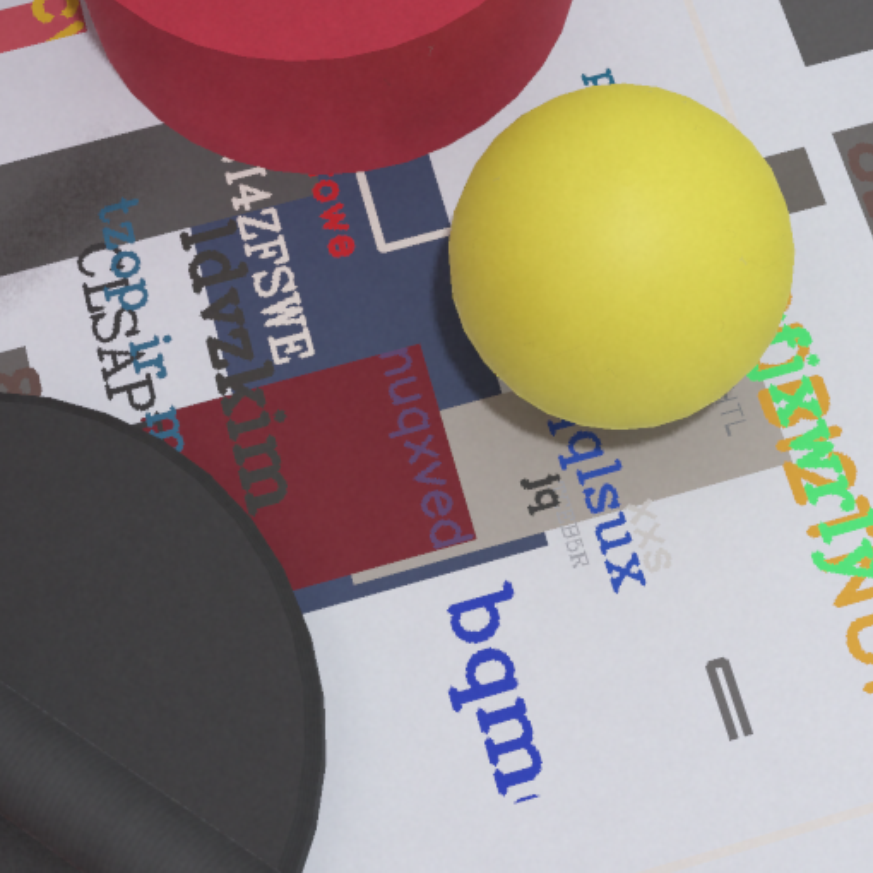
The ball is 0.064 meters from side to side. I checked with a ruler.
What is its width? 0.064 meters.
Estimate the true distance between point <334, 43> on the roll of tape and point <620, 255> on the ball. Roughly 0.077 meters.
